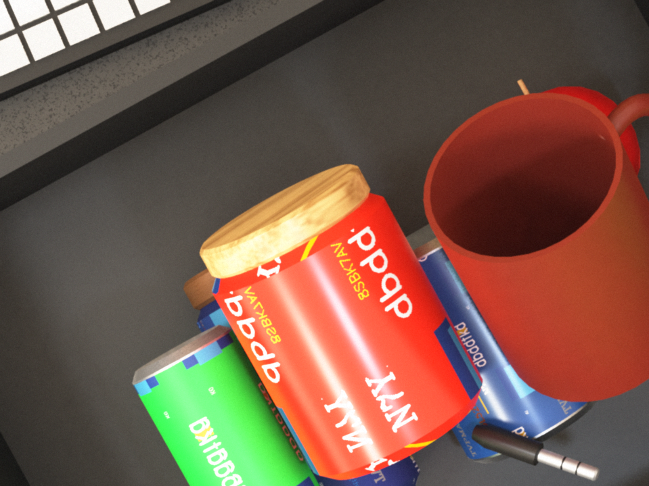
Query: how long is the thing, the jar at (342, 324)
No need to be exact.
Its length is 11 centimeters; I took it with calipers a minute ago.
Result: 11 centimeters
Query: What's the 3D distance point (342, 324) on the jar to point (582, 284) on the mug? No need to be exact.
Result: approximately 9 centimeters
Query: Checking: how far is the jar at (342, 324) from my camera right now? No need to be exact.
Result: approximately 89 centimeters
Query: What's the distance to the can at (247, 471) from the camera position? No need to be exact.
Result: approximately 93 centimeters
